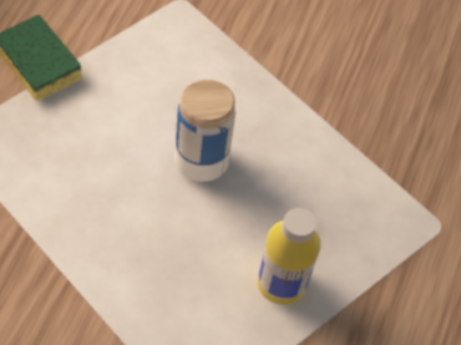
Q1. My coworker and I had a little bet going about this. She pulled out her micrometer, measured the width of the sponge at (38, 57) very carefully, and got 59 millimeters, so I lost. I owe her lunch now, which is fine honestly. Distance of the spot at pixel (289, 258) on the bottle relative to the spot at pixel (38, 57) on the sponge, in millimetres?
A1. 350

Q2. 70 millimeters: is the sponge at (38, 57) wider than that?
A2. No.

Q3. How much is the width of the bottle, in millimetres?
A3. 42

